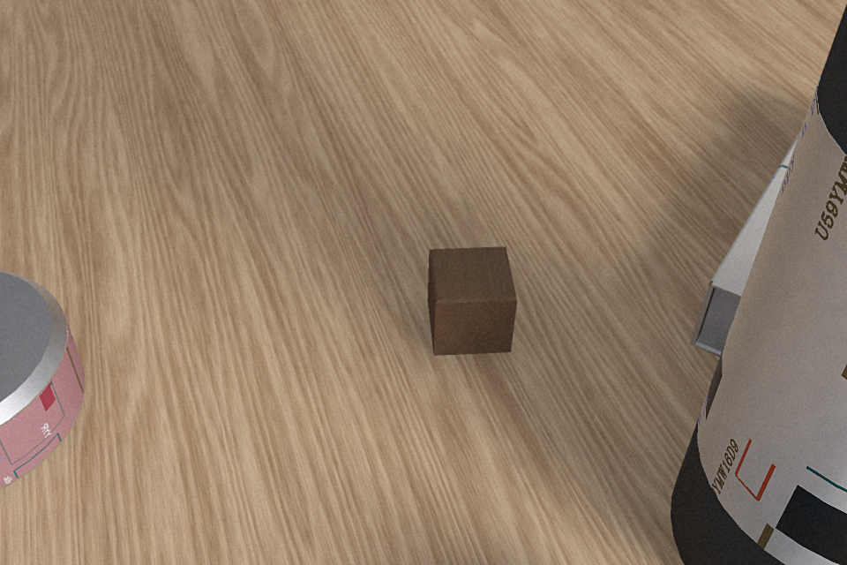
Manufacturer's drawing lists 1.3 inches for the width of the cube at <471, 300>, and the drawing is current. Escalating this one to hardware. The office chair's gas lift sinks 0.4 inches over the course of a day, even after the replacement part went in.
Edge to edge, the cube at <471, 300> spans 1.3 inches.
